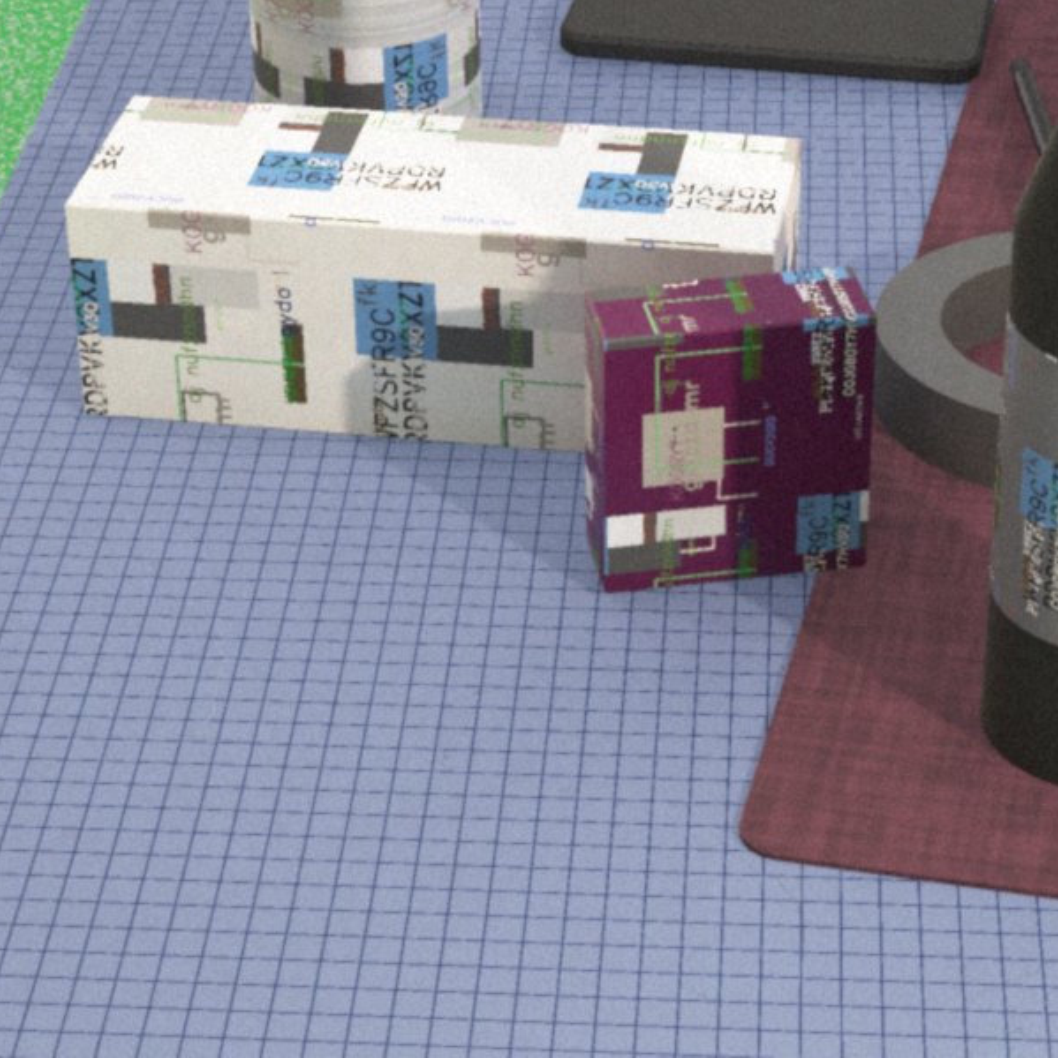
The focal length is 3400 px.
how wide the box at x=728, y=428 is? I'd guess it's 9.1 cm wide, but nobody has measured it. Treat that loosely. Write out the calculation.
Distance from the camera ≈ 87.2 cm
Edge pixels: (587, 442), (871, 416)
Size in pixels = √((871 − 587)² + (442 − 416)²) = 285 px
Real size = distance from the camera × size in pixels / focal length = 87.2 × 285 / 3400 = 7.3 cm
